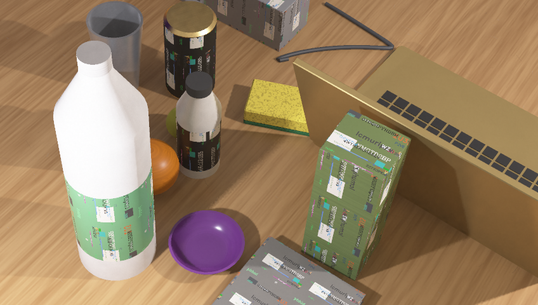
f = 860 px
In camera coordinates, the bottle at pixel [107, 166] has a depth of 80.2 cm.
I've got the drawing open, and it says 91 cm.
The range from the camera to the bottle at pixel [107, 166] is 91 cm.
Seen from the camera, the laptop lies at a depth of 101.5 cm.
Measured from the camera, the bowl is 112.9 cm away.
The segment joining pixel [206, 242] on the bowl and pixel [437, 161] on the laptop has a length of 32.2 cm.
